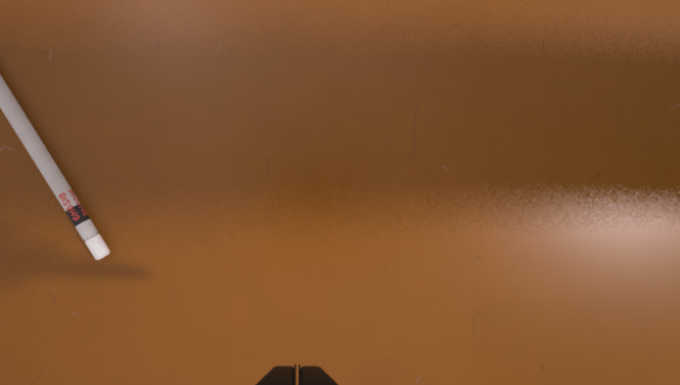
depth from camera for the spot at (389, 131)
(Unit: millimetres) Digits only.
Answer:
266
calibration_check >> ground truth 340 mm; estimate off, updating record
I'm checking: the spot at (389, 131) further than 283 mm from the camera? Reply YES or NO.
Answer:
YES
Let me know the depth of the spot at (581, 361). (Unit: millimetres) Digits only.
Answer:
366
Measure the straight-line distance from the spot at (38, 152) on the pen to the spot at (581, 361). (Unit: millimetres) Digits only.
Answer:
382
